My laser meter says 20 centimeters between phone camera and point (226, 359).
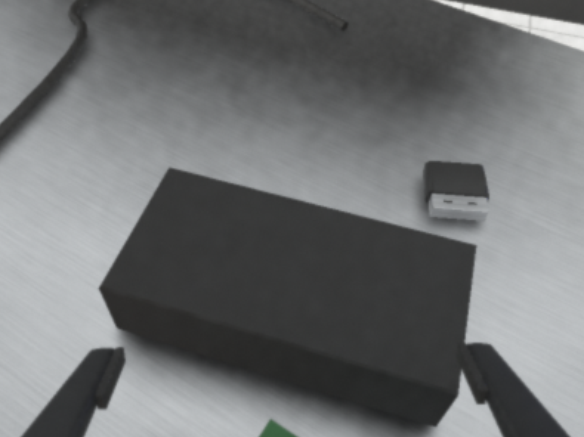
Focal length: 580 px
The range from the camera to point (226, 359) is 20 centimeters.
